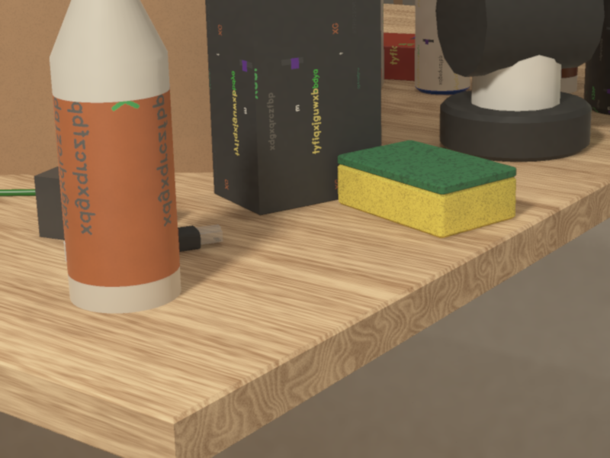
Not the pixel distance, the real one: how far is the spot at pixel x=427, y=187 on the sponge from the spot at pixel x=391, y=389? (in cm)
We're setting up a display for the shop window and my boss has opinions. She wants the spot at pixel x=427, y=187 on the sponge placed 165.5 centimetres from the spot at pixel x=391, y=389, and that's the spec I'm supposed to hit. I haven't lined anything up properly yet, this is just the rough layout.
150.3 centimetres
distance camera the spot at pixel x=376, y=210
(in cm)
81.4 centimetres
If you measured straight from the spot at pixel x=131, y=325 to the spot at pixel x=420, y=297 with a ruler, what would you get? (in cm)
16.3 centimetres
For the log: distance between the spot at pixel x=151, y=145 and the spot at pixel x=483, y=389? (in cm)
166.6 centimetres
